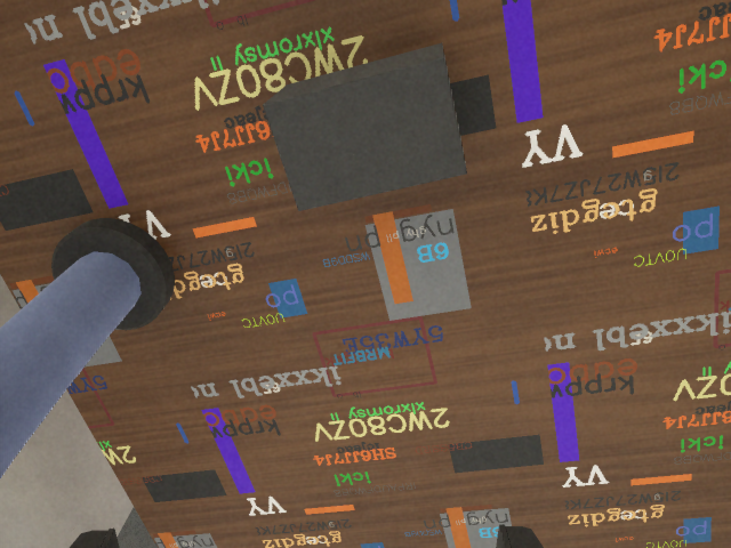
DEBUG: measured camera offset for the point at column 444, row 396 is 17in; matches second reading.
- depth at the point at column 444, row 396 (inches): 17
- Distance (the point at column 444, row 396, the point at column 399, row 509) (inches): 4.9
